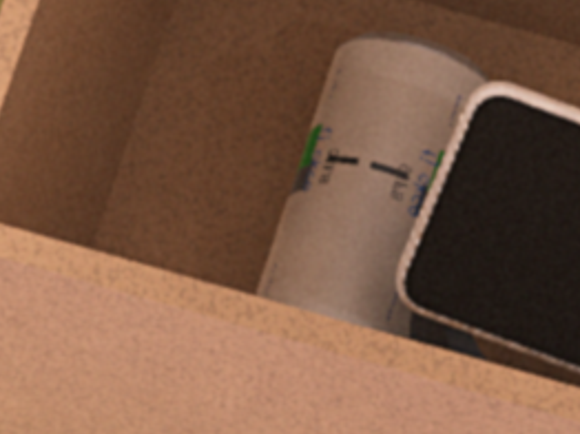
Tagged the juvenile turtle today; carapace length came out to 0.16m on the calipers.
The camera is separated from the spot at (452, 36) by 1.67m.
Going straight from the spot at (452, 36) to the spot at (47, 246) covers 0.29m.
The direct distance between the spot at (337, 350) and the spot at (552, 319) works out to 0.14m.
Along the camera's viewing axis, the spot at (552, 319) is 1.53m out.
